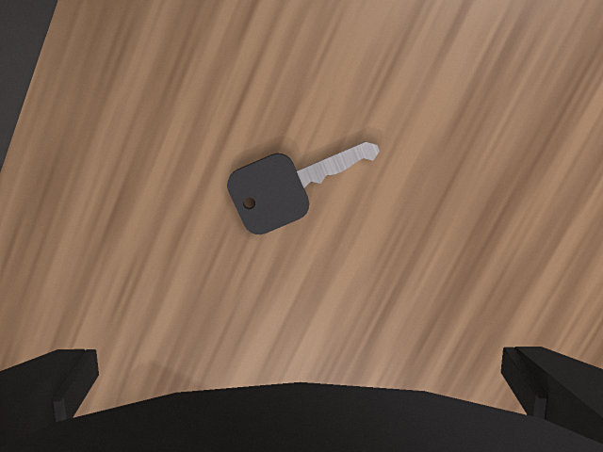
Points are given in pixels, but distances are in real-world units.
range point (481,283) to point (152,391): 12 cm
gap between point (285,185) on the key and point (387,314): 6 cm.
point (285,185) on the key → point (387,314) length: 6 cm
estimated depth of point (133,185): 20 cm
